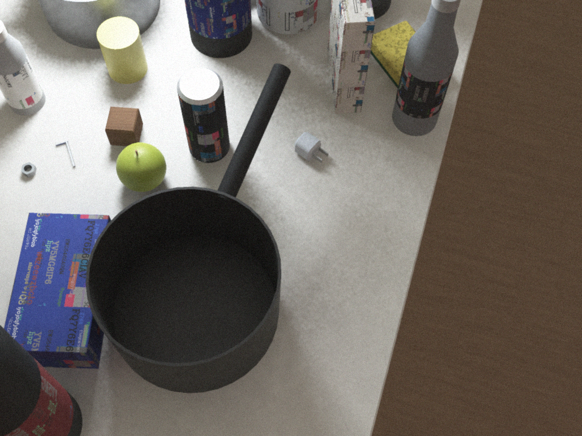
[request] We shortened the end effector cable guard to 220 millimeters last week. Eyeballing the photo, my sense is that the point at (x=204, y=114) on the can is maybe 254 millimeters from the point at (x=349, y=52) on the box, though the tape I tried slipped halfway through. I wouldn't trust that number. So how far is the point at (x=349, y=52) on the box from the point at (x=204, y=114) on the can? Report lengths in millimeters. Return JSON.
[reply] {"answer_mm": 188}
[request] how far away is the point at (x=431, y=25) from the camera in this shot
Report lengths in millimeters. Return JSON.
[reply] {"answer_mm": 825}
